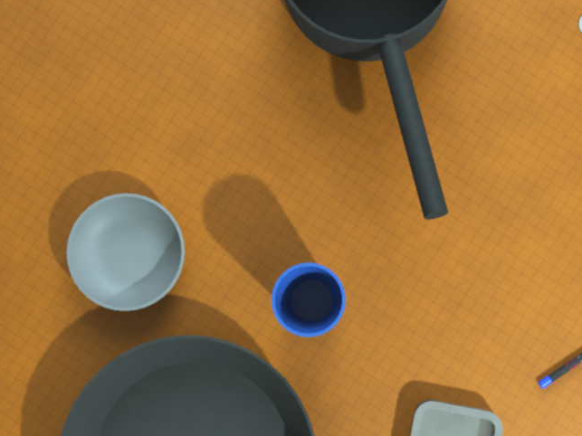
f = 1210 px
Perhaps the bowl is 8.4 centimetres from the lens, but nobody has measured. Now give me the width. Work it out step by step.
Distance ≈ 114.7 cm
Endpoints: (67, 252), (184, 252)
Apparent size = 184 - 67 = 117 px
True size = distance × apparent size / focal length = 114.7 × 117 / 1210 = 11.1 cm
